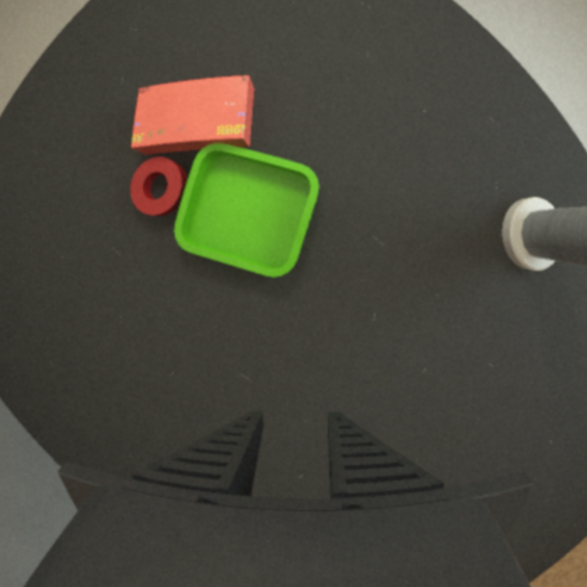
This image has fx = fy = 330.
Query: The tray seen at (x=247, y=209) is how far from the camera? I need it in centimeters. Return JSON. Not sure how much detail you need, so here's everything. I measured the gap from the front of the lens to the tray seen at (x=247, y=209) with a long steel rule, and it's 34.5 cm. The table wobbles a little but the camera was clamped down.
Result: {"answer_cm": 34.5}
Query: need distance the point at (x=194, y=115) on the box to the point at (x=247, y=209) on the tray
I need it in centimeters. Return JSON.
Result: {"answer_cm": 11.8}
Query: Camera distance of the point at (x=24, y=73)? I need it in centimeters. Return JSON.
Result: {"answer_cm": 96.6}
